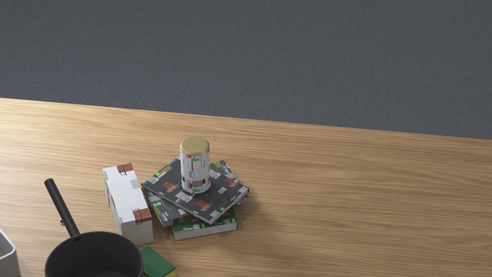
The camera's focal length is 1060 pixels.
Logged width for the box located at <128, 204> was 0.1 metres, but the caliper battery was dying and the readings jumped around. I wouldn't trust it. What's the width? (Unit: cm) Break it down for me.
Distance from the camera ≈ 236.8 cm
Opposite edges: (111, 210), (145, 199)
Span in pixels = √((145 - 111)² + (210 - 199)²) = 36 px
Physical span = distance from the camera × span in pixels / focal length = 236.8 × 36 / 1060 = 8.0 cm
